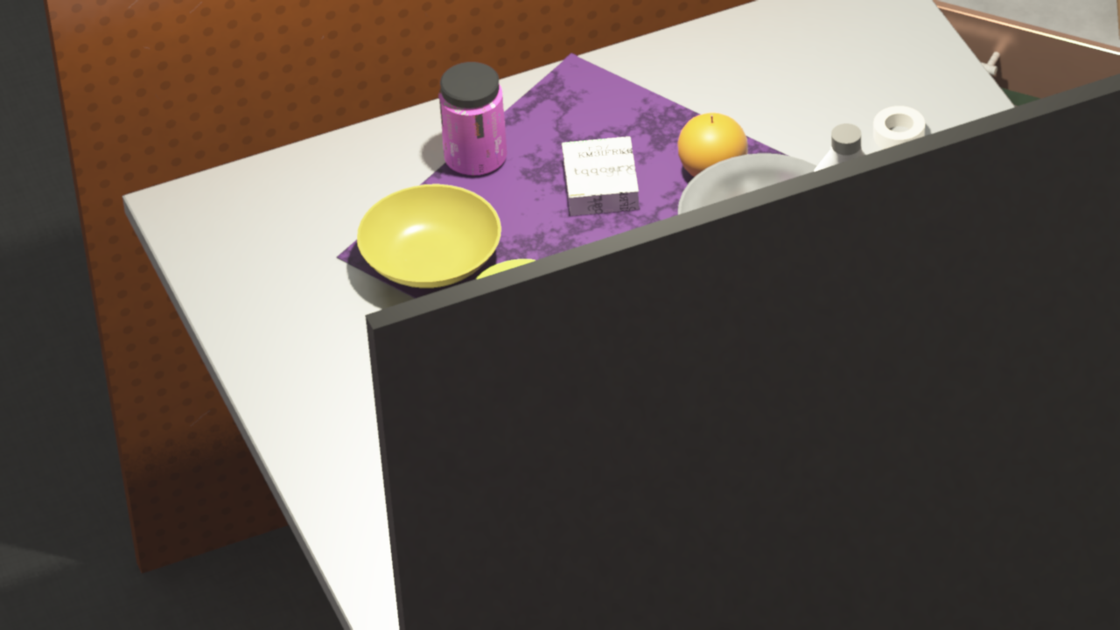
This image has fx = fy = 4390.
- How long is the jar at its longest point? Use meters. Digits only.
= 0.12
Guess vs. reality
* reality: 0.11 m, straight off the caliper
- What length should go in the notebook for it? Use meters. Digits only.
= 0.11
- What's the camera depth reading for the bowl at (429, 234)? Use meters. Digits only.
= 4.17
